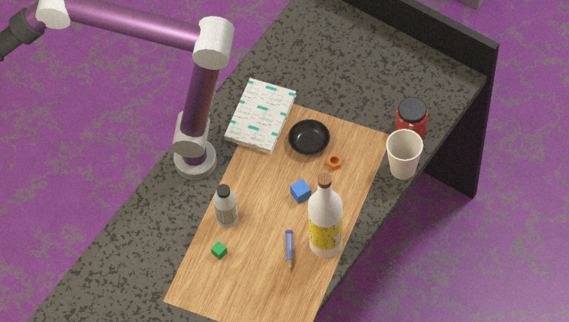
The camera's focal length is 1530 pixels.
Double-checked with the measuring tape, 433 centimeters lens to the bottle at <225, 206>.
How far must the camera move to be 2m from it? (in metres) 2.33m.
